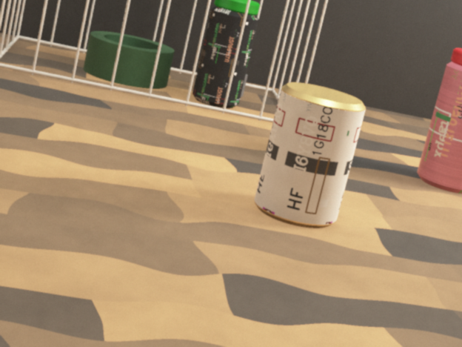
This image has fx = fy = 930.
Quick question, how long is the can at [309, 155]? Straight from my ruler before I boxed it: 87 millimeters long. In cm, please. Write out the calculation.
True span = 8.7 cm (from the question)
So the length is 8.7 cm.
